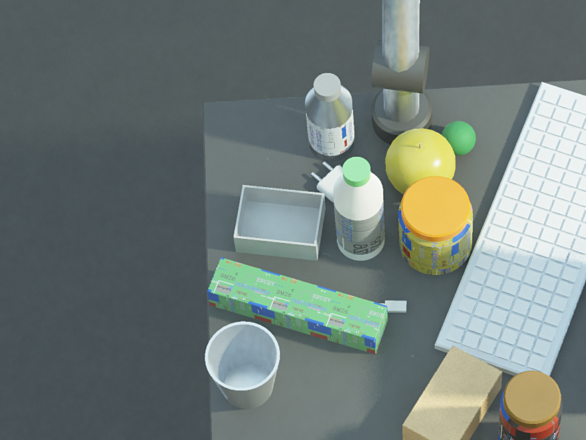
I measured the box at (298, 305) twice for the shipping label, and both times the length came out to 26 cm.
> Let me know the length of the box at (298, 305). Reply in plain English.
No need to estimate: it's 26 cm.
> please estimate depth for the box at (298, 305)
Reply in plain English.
The camera is 336 cm from the box at (298, 305).
